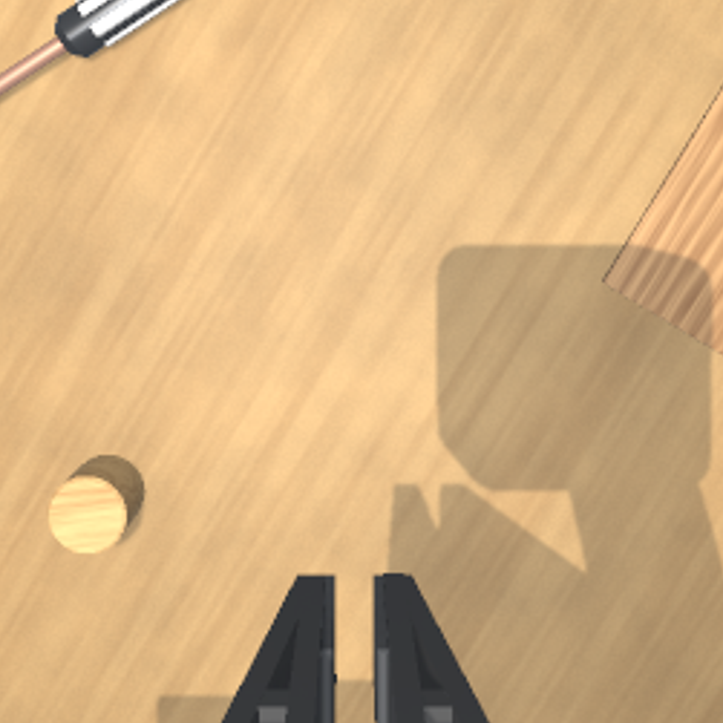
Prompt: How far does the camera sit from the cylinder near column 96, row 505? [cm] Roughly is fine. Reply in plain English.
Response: The distance from the camera to the cylinder near column 96, row 505 is 24cm.

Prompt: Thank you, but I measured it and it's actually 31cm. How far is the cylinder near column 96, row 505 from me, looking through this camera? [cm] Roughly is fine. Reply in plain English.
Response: The cylinder near column 96, row 505 sits 31cm from the camera.

